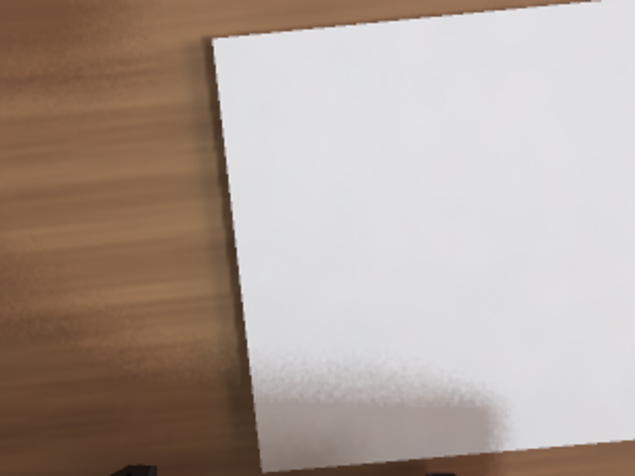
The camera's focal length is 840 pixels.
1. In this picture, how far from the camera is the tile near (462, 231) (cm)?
About 12 centimetres from the camera.
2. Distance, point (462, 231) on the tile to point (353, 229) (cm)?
That's roughly 1.6 centimetres.
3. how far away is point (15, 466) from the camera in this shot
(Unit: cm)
Point (15, 466) sits about 13.4 centimetres away.
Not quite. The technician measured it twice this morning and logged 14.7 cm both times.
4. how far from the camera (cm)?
The depth is 14.7 centimetres.
